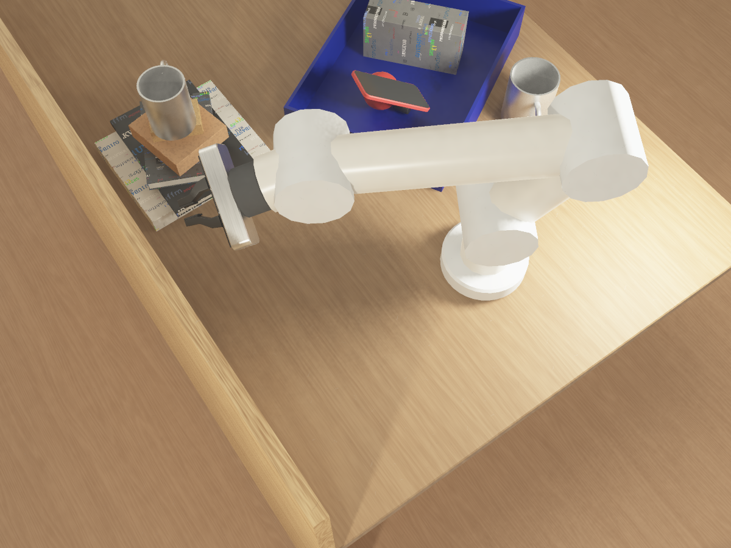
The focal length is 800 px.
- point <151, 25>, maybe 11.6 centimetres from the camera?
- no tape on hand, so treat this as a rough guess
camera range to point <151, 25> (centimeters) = 156.8
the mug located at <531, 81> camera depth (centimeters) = 144.2
